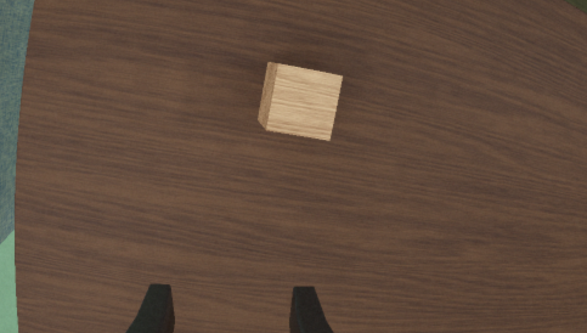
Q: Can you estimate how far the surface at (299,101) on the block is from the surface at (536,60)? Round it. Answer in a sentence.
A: The direct distance between the surface at (299,101) on the block and the surface at (536,60) works out to 0.28 m.
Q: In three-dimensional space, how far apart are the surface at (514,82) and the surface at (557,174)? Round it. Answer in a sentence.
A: In the real scene, the surface at (514,82) and the surface at (557,174) are separated by 0.13 m, point to point.
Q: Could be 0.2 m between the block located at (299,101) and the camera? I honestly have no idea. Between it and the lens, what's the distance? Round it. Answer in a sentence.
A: Along the camera's viewing axis, the block located at (299,101) is 0.32 m out.
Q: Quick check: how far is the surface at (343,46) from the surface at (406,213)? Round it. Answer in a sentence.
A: The segment joining the surface at (343,46) and the surface at (406,213) has a length of 0.17 m.
